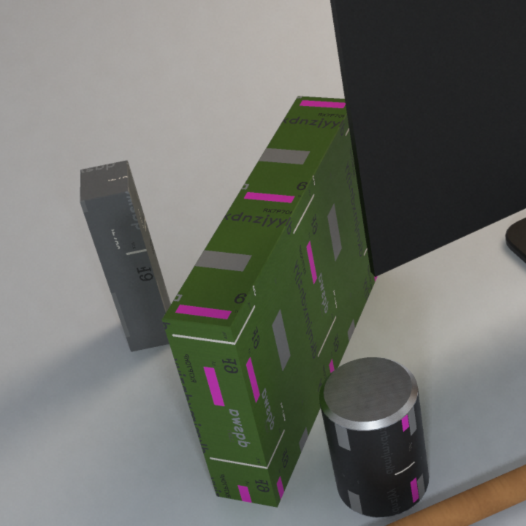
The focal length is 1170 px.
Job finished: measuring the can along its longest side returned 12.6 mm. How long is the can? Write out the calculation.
12.6 mm can't be right, so I'll go by the picture.
Distance from the camera: about 89.4 cm
Edges: (361, 358), (392, 515)
Apparent span = sqrt((392 - 361)^2 + (515 - 358)^2) = 160 px
Real span = distance from the camera * apparent span / focal length = 89.4 * 160 / 1170 = 12.2 cm
